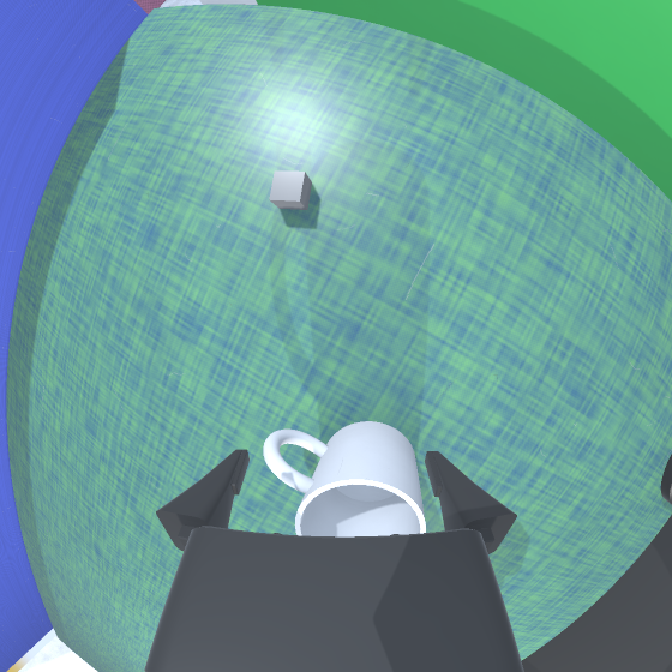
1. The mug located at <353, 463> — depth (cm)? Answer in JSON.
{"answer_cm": 16.7}
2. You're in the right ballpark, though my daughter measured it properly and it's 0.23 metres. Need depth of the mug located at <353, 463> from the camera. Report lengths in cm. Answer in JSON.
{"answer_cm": 23}
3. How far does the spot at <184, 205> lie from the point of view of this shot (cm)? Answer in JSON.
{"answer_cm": 32.4}
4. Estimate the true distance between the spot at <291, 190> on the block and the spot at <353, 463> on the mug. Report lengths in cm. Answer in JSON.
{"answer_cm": 23.9}
